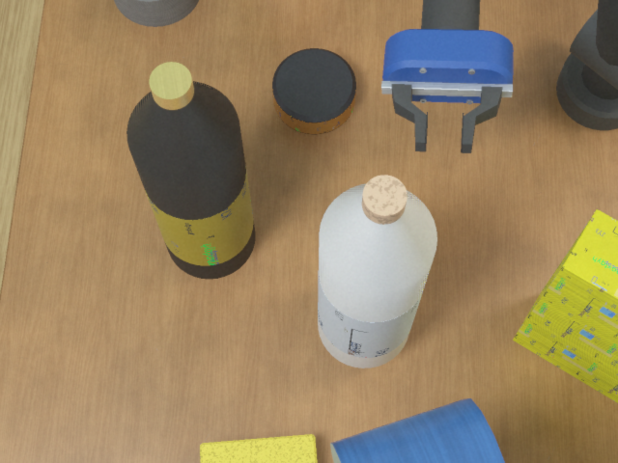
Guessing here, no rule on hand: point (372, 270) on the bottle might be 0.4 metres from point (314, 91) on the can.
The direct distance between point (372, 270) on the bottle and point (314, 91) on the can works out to 0.344 metres.
